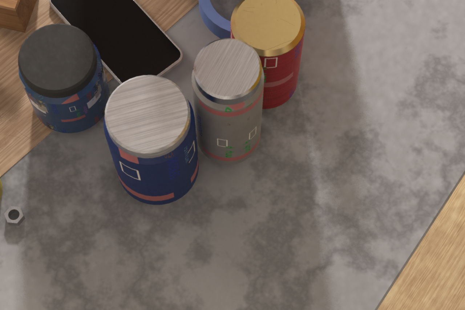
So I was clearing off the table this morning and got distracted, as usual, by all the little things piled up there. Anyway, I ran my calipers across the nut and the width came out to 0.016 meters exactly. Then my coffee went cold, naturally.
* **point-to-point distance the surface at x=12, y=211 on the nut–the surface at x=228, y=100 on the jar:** 0.244 meters
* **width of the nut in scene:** 0.016 meters
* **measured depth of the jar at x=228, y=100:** 0.781 meters
